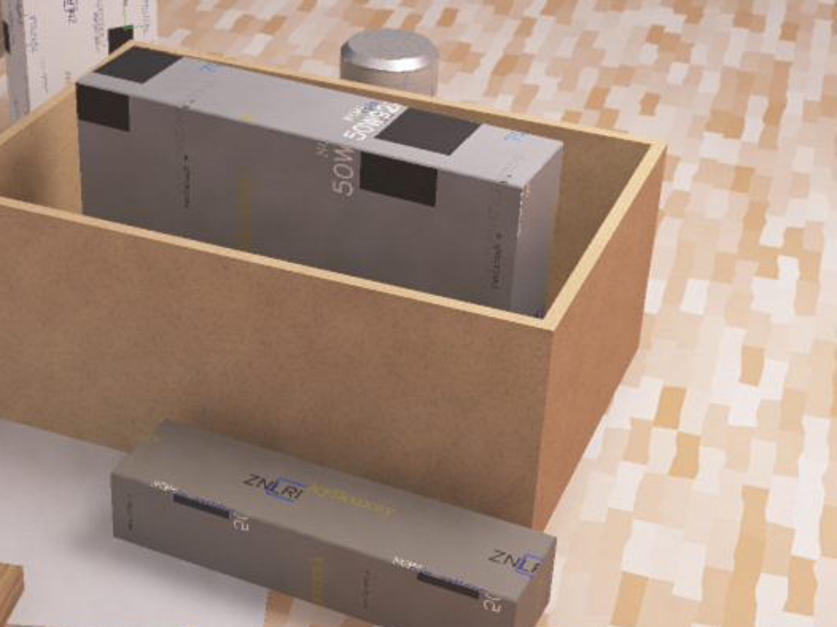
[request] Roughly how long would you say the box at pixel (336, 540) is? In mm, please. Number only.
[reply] 195
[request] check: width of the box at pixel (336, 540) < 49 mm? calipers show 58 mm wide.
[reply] no
